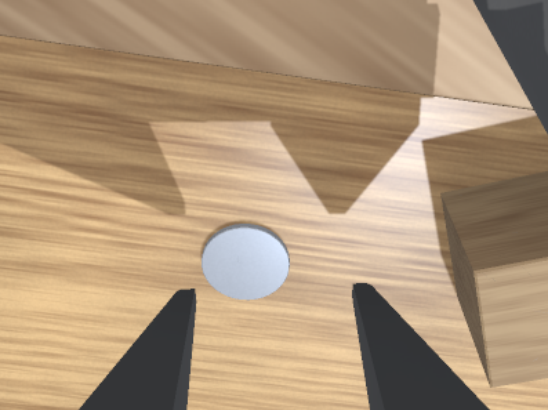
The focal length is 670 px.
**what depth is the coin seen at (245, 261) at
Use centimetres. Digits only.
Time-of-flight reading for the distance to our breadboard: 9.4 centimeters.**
16.7

